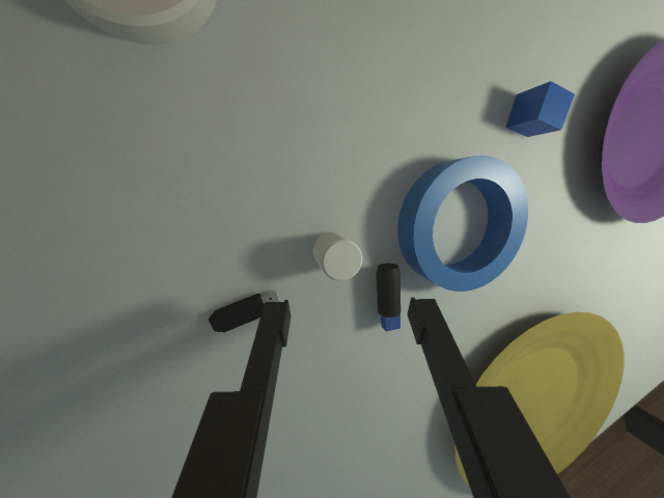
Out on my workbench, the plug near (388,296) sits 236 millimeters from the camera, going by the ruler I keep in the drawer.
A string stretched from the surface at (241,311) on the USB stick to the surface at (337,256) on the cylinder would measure 99 millimeters.
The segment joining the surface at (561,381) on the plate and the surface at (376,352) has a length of 313 millimeters.
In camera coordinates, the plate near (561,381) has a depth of 364 millimeters.
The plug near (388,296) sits 236 millimeters from the camera.
